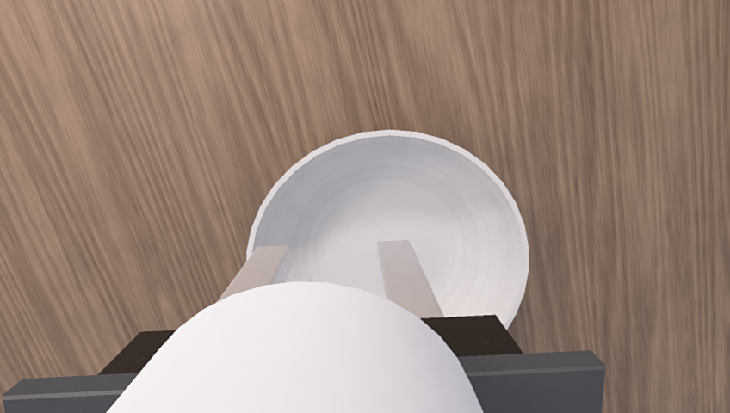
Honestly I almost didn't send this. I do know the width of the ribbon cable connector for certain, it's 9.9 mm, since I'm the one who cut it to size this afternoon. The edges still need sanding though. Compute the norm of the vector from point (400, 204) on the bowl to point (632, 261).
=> Approx. 167 mm.
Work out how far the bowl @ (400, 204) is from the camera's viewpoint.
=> Approx. 273 mm.
